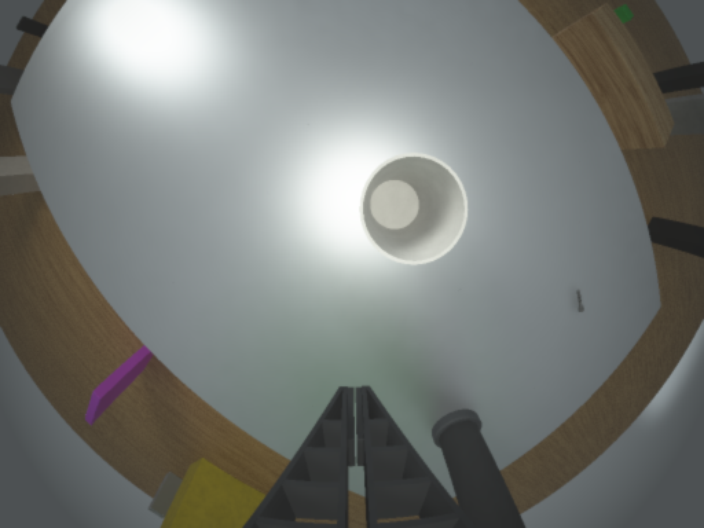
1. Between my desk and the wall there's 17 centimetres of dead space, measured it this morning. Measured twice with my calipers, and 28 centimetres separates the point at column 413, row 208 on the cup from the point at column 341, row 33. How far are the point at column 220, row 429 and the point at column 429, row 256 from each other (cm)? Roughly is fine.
239
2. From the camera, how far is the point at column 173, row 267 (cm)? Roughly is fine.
38
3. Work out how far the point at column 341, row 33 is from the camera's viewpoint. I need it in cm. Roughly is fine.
30
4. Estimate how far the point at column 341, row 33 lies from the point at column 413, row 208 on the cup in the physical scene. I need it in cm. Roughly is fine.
28
